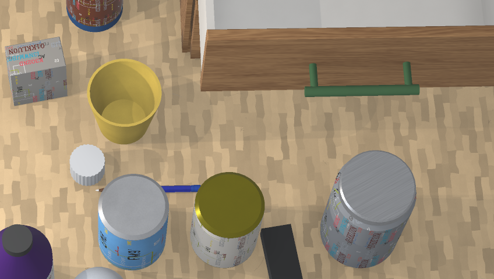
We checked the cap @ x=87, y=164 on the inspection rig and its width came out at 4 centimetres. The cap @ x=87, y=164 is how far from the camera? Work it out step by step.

Physical size = 4.0 cm (as stated)
Edges: (70, 165), (104, 165)
Apparent size = 104 - 70 = 34 px
Focal length ~ 1740 px
Distance from the camera = focal length * physical size / apparent size = 1740 * 4.0 / 34 = 204.7 cm
